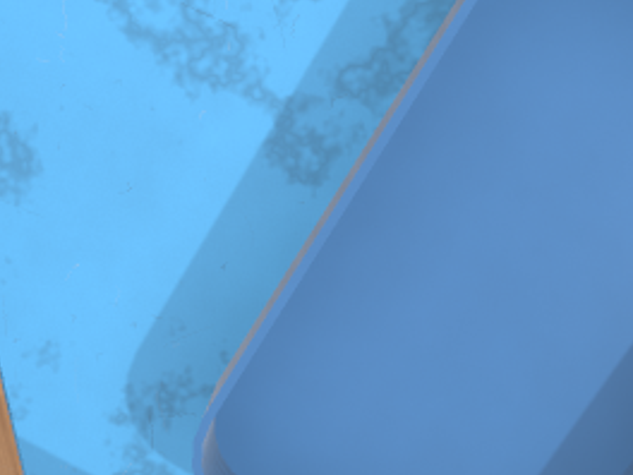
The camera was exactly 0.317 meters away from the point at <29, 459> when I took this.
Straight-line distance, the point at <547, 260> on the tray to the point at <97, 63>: 0.172 meters.
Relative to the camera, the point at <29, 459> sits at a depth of 0.317 meters.
